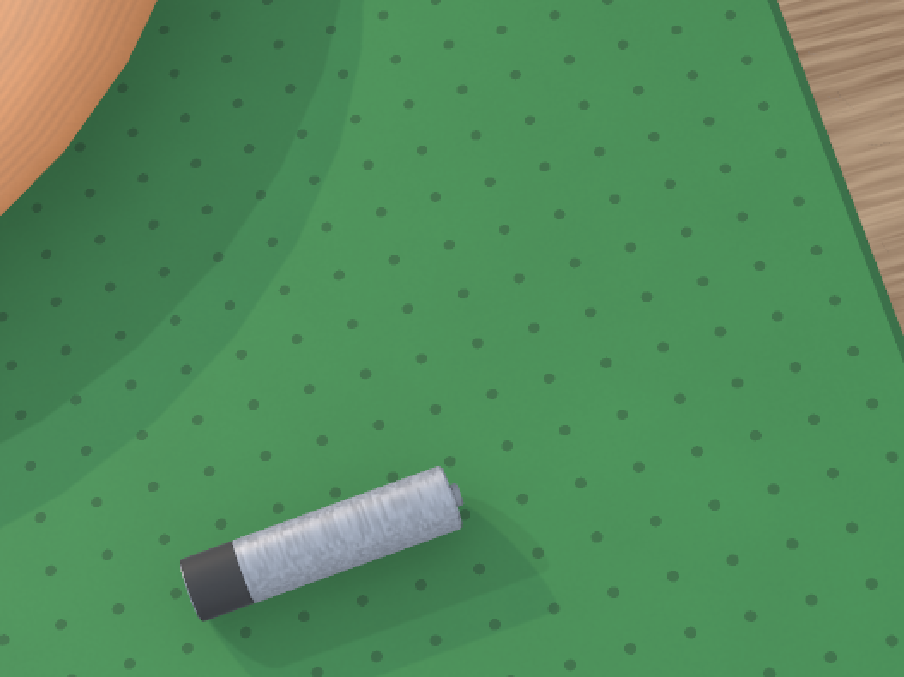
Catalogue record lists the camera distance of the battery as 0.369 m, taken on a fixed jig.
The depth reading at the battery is 0.369 m.
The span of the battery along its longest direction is 0.045 m.
